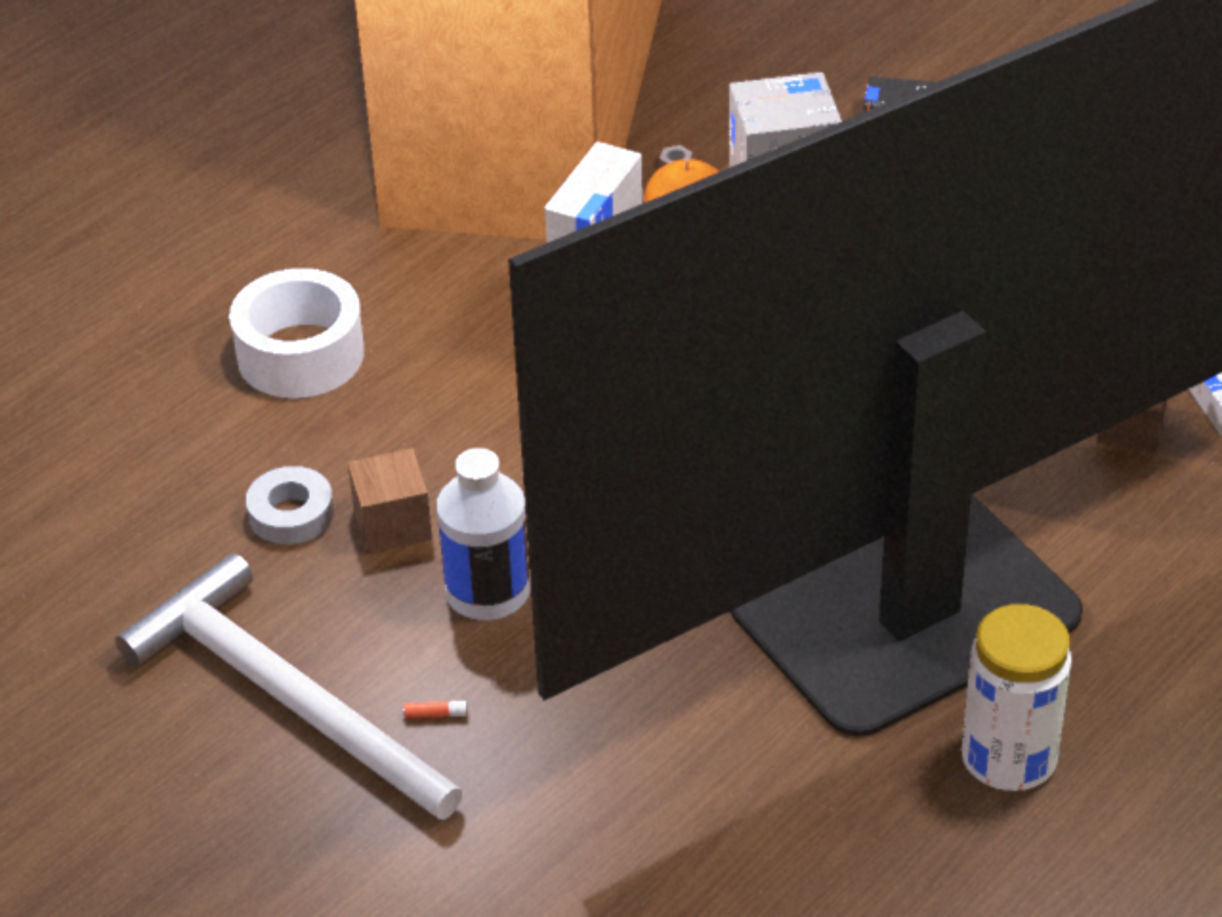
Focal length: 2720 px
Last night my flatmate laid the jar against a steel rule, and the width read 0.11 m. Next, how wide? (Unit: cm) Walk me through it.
Real size ≈ 11.0 cm (your figure)
There's nothing to calculate: the width is 11.0 cm.
